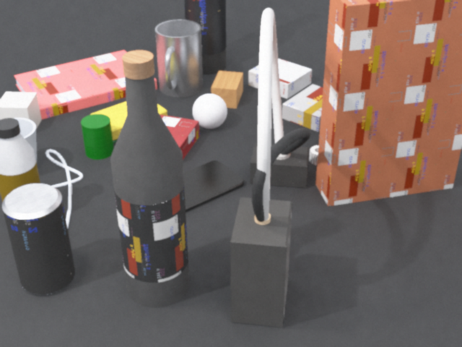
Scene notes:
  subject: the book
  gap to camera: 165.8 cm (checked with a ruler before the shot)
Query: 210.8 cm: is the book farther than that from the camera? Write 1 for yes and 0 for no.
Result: 0
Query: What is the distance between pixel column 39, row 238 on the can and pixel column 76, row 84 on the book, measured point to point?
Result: 70.2 cm
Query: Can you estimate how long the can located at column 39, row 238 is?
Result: 17.9 cm
